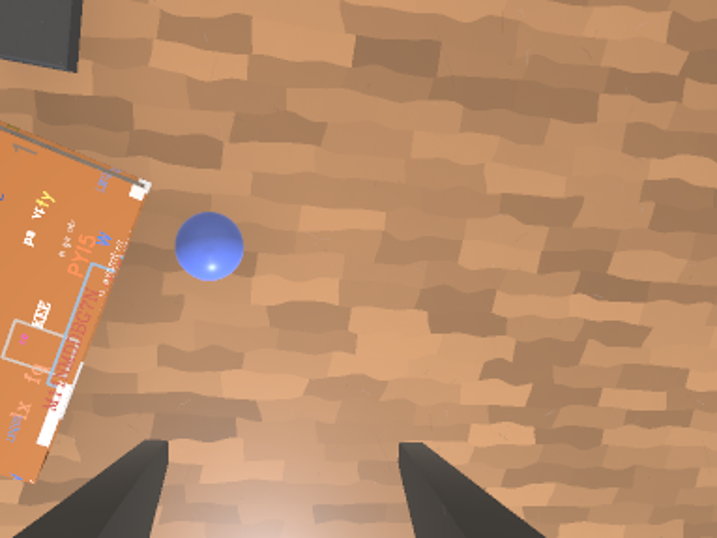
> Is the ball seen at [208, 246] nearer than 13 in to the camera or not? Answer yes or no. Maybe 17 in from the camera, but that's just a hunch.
Yes.
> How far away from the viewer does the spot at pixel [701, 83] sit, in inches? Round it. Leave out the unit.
11
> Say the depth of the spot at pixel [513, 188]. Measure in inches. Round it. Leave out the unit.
11
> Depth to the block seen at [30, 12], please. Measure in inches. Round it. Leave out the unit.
7
